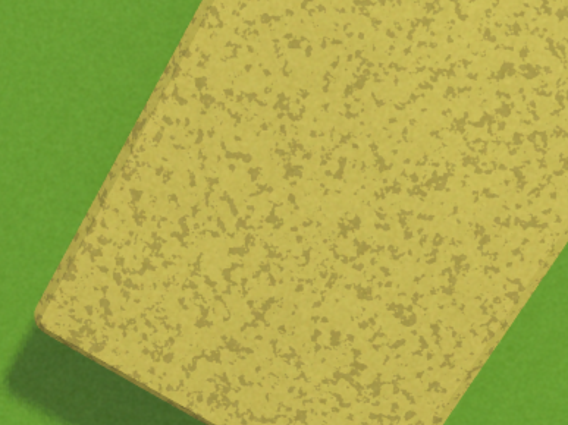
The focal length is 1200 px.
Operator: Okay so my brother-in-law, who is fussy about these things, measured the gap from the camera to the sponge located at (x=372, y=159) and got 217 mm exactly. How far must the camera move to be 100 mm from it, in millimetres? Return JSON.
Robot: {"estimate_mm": 117}
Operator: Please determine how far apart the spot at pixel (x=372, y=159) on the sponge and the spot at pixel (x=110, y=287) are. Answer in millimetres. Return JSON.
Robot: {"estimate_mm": 56}
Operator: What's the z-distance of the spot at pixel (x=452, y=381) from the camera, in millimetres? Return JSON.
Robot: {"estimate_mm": 226}
